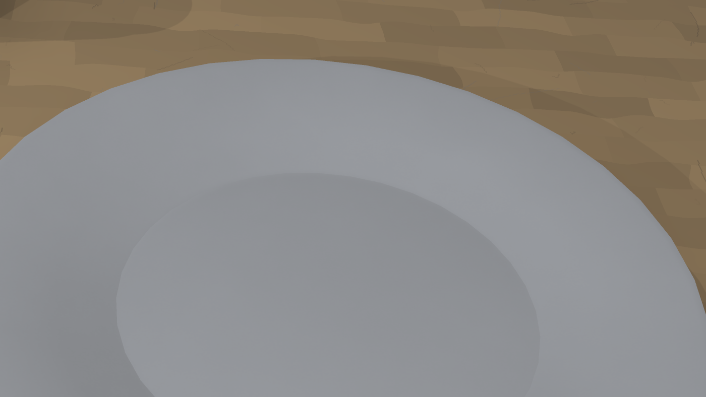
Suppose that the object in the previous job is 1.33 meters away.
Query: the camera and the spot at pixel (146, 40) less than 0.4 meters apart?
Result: no
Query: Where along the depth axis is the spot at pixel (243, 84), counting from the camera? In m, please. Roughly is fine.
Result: It's about 0.49 meters away.
